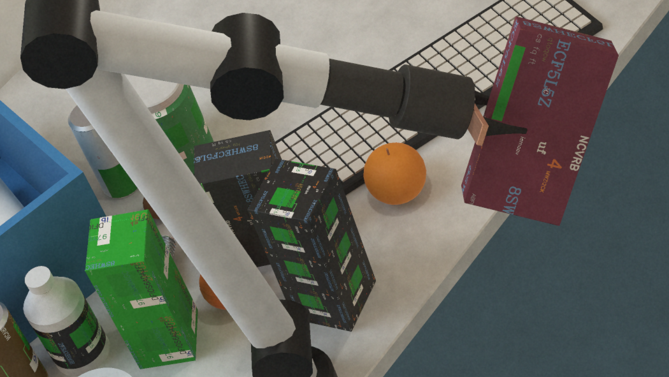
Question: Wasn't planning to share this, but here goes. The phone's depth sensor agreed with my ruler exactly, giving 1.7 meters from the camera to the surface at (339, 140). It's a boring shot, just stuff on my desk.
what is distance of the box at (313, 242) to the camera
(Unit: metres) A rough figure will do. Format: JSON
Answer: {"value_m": 1.5}

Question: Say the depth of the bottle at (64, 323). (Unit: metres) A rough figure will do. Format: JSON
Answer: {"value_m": 1.5}

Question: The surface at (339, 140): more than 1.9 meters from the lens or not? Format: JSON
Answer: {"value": false}

